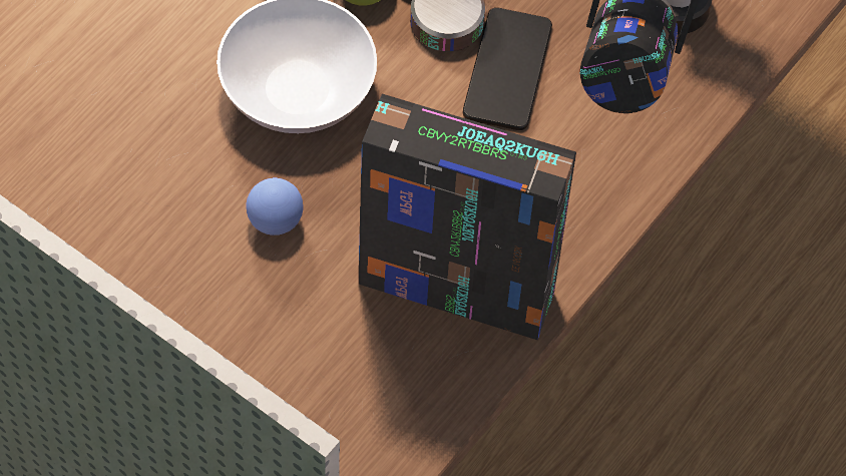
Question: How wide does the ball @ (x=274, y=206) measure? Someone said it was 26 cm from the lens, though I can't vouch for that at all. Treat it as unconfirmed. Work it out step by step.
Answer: Distance from the camera ≈ 282.4 cm
Opposite edges: (247, 206), (302, 206)
Size in the image = 302 - 247 = 55 px
Focal length ≈ 2610 px
Real size = distance from the camera * size in the image / focal length = 282.4 * 55 / 2610 = 6.0 cm
